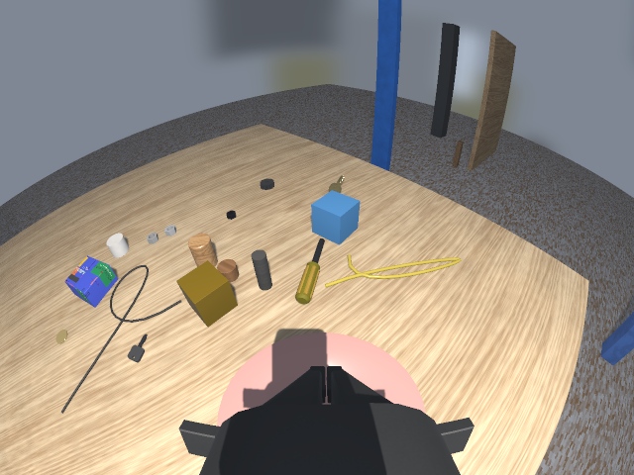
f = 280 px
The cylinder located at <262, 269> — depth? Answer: Approximately 32.6 centimeters
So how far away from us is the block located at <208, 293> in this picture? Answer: Approximately 28.6 centimeters
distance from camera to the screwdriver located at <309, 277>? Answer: Approximately 34.1 centimeters
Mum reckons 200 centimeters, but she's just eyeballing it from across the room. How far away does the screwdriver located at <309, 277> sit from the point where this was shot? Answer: Approximately 34.1 centimeters
